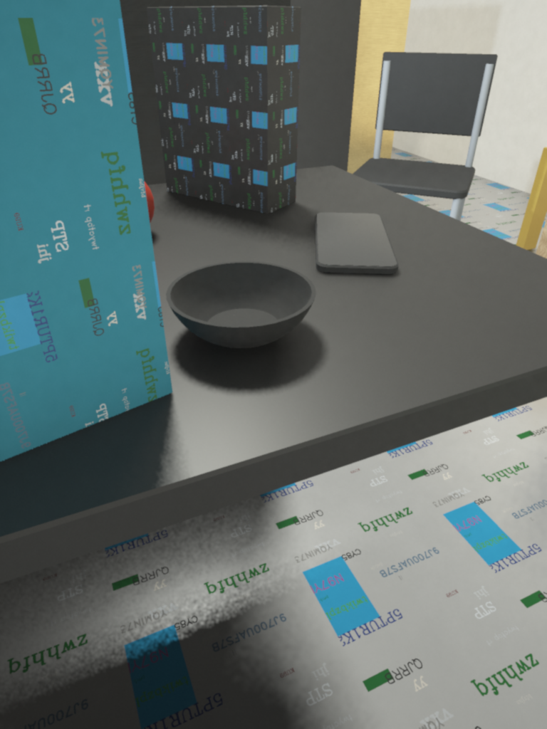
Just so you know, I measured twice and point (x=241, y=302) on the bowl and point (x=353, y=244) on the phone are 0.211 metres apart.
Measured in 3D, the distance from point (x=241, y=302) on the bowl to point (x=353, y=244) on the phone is 0.211 metres.
